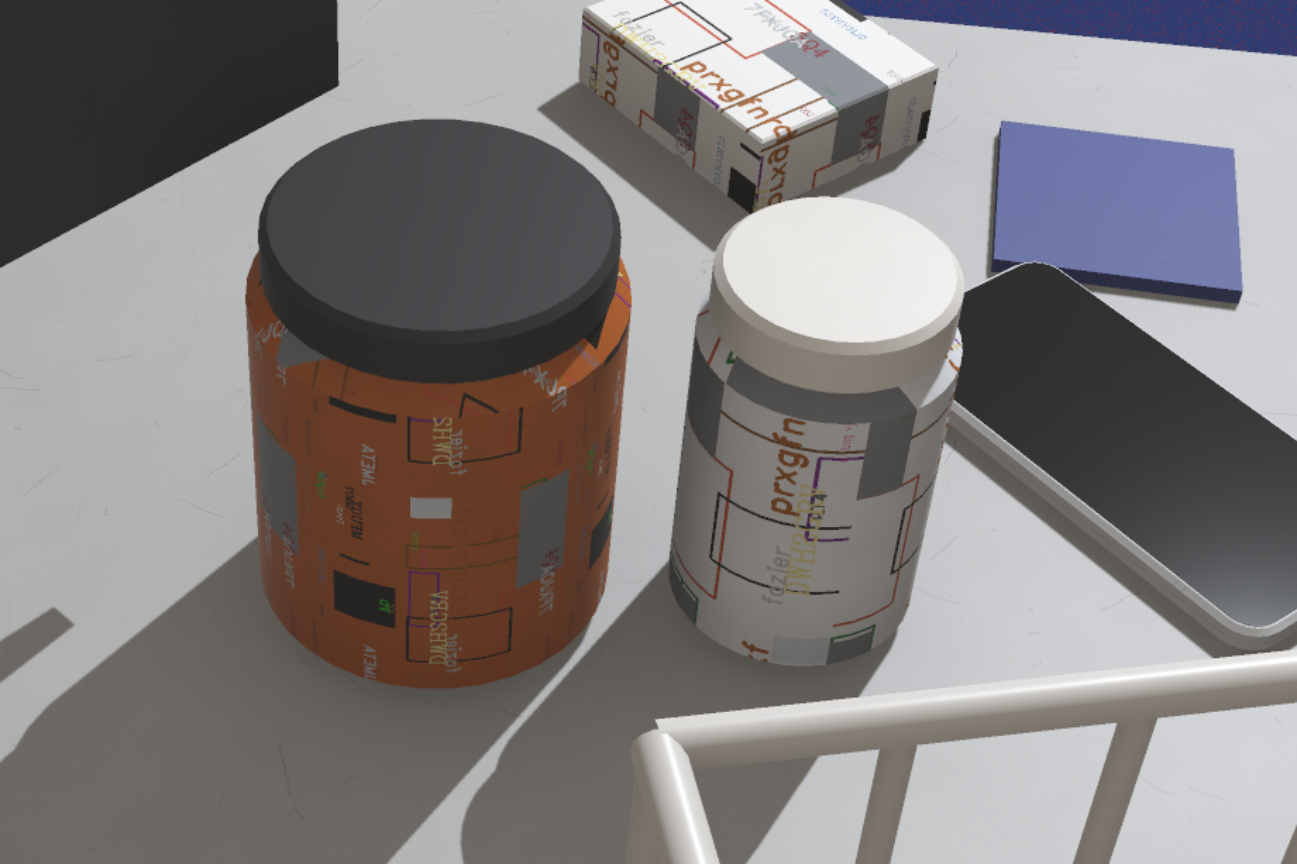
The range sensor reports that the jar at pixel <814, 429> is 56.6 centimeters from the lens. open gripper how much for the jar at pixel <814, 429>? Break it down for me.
Distance ≈ 56.6 cm (as stated)
Edges: (687, 405), (940, 456)
Size in pixels = √((940 − 687)² + (456 − 405)²) = 258 px
Focal length ≈ 2440 px
Real size = distance × size in pixels ÷ focal length = 56.6 × 258 ÷ 2440 = 6.0 cm
